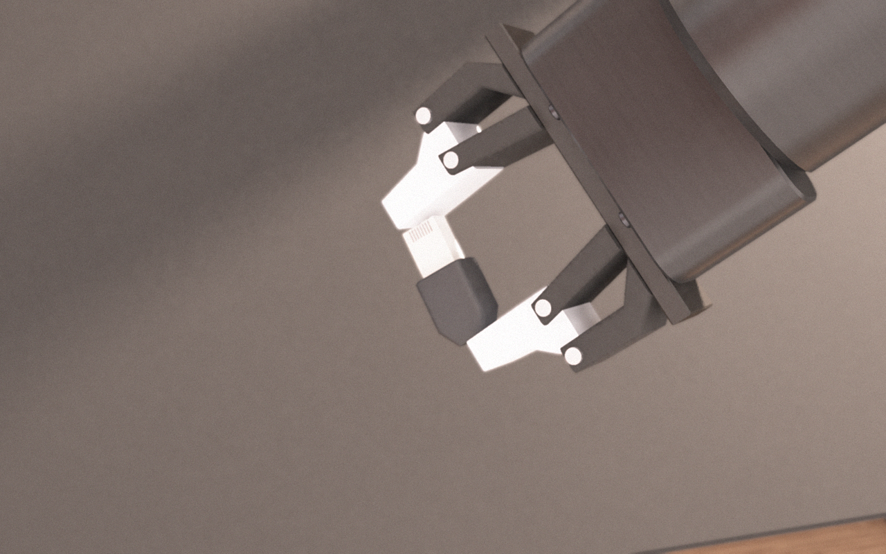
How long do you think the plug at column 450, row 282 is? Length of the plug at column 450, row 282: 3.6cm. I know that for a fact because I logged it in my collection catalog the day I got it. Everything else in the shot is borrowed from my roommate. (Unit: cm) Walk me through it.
Real span ≈ 3.6 cm, as given
Answer: 3.6 cm
